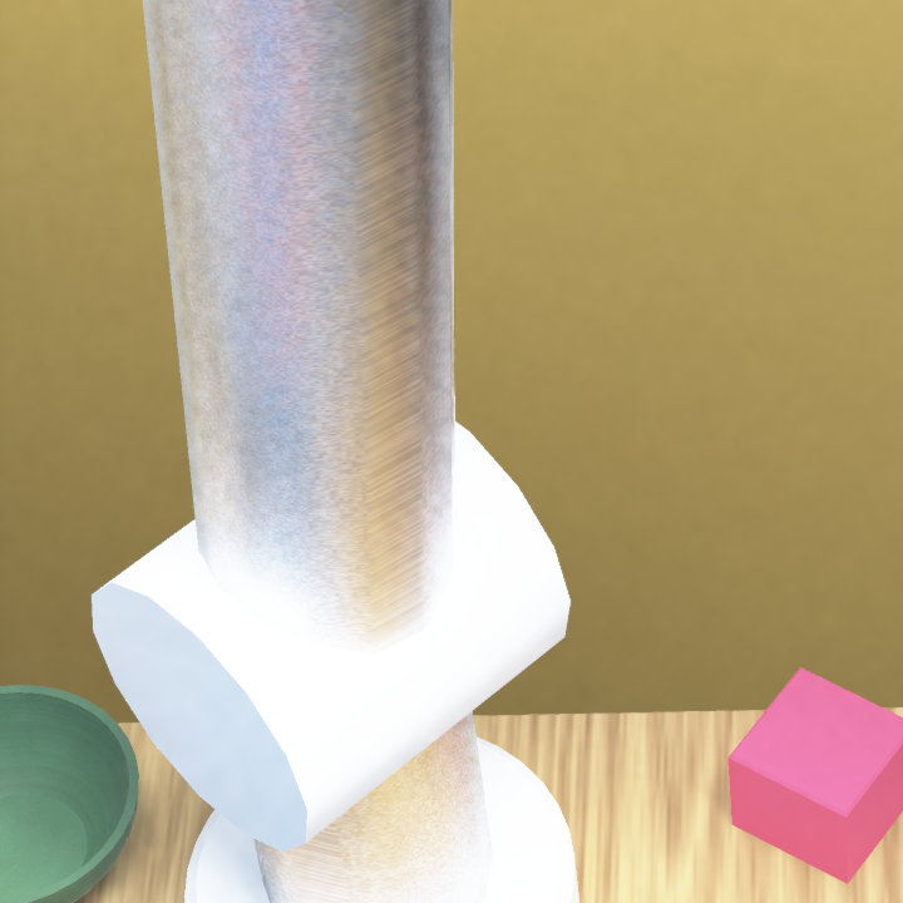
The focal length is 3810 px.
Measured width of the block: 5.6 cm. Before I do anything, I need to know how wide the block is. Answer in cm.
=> 5.6 cm
